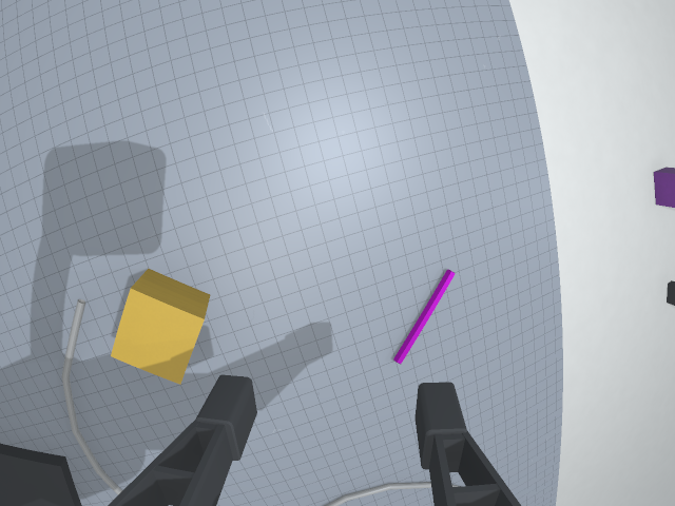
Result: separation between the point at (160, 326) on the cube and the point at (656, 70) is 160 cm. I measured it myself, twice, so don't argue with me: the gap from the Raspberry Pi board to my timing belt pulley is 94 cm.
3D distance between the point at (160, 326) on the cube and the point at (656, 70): 160 cm
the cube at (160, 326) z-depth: 15 cm
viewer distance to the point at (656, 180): 106 cm
